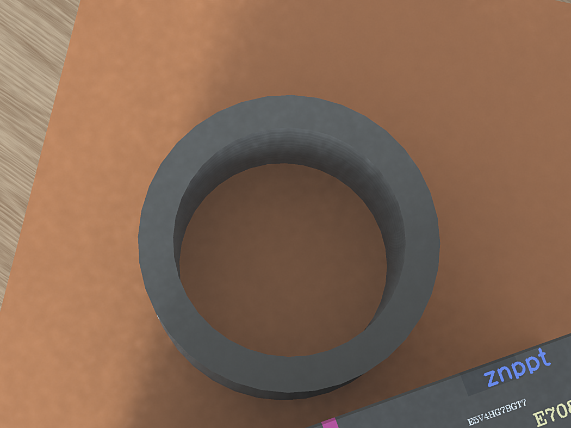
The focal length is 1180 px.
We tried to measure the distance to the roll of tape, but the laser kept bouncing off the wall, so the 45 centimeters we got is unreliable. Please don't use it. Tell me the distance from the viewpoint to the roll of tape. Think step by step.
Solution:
True size ≈ 9.9 cm
Endpoints: (163, 327), (413, 160)
Size in pixels = sqrt((413 - 163)^2 + (327 - 160)^2) = 301 px
Depth = focal length * true size / size in pixels = 1180 * 9.9 / 301 = 38.8 cm
